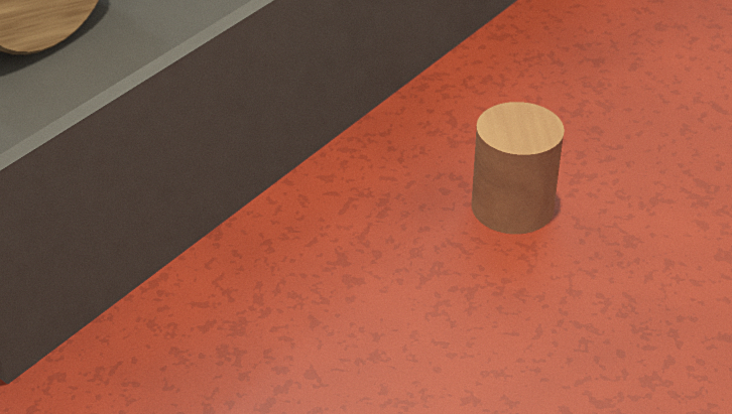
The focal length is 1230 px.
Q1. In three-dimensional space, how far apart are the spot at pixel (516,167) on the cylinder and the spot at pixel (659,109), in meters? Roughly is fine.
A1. My estimate is 0.1 m.

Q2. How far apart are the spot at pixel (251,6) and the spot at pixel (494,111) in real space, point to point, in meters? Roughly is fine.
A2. Around 0.09 m.

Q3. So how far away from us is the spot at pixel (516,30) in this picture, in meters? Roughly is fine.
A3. I'd say 0.53 m.

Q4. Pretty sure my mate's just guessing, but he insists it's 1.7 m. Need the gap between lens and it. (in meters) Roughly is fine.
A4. It's roughly 0.53 m from the lens.

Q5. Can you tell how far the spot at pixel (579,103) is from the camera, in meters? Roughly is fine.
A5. Its depth is about 0.49 m.

